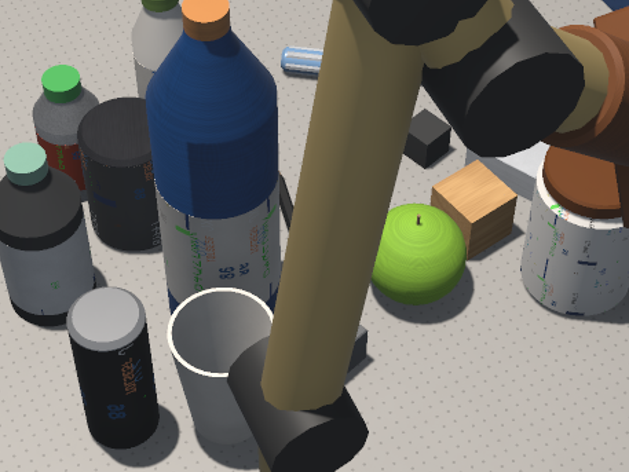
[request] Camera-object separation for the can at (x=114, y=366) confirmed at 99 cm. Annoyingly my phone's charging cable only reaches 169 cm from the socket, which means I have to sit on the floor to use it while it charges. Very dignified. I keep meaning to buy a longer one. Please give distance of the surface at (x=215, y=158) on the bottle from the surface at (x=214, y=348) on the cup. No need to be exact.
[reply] 18 cm
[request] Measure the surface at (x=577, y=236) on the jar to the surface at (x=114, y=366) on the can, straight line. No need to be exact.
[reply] 35 cm
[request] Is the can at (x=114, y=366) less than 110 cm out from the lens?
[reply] yep
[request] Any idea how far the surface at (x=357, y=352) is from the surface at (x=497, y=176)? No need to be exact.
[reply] 22 cm
